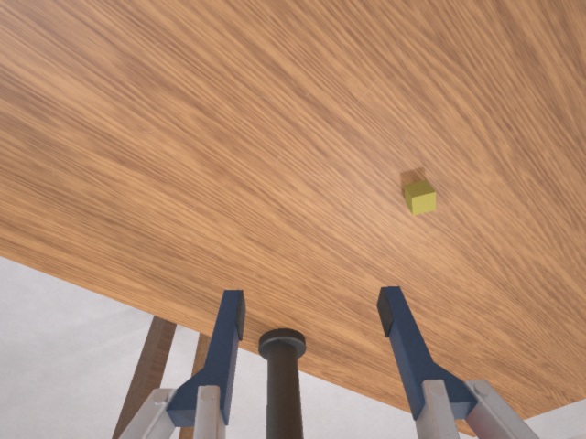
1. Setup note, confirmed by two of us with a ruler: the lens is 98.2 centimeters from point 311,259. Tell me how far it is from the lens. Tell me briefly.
The camera depth at point 311,259 is 98.2 centimeters.
